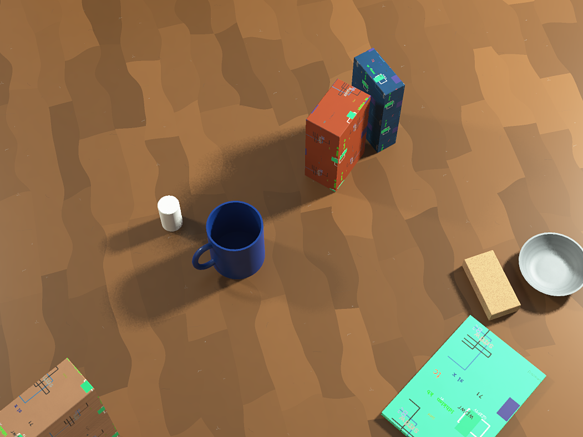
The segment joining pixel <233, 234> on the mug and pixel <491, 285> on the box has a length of 0.43 meters.
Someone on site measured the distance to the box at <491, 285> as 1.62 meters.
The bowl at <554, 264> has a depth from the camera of 1.66 meters.
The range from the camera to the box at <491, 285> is 1.62 meters.
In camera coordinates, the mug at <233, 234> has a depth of 1.69 meters.
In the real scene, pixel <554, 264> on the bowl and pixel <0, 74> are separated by 1.06 meters, point to point.
